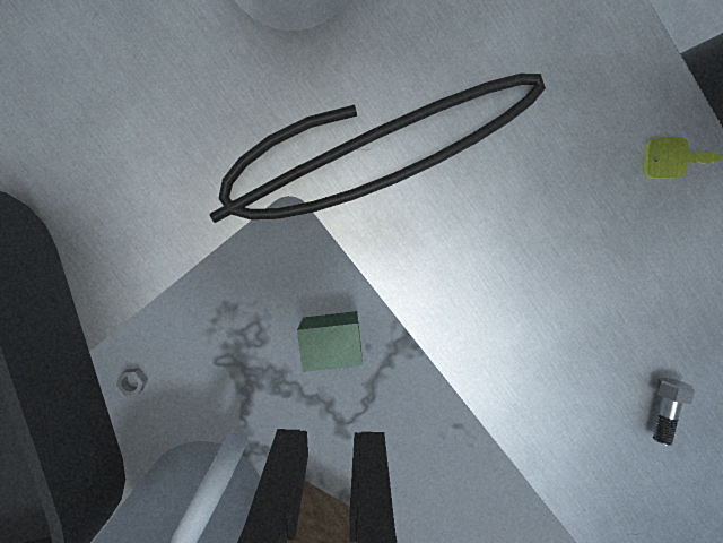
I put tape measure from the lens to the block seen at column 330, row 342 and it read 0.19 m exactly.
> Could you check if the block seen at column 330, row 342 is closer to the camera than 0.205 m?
Yes.
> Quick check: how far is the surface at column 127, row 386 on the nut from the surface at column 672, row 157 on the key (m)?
0.276
